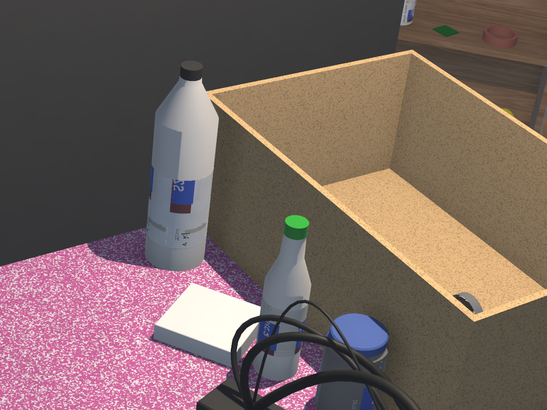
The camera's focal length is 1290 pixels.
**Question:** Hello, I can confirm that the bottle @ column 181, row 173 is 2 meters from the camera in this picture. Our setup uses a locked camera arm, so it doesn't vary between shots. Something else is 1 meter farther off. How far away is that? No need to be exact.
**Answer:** 3 meters

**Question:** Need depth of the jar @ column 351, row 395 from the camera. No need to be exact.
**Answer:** 1.8 meters

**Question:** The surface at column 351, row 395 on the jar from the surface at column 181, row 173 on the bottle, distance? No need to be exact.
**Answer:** 0.5 meters

